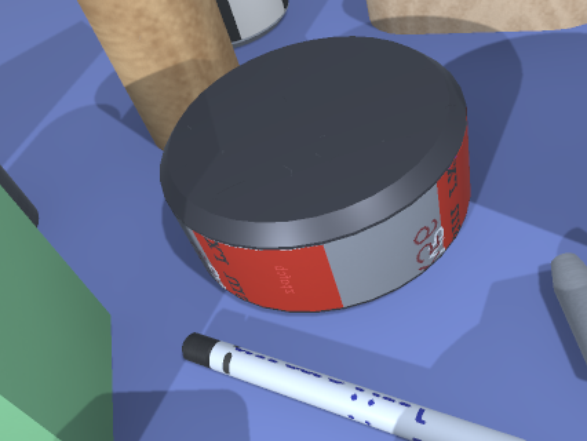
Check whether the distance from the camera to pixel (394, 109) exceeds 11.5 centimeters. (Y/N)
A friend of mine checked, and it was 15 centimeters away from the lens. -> Y
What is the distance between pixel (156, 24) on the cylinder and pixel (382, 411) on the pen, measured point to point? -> approx. 13.3 centimeters
